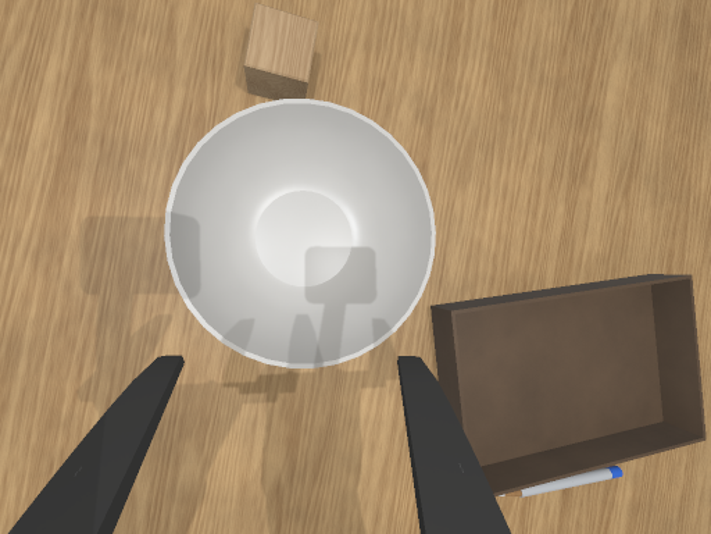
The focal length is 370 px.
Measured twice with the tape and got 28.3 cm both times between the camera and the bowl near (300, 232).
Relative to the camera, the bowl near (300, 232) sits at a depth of 28.3 cm.
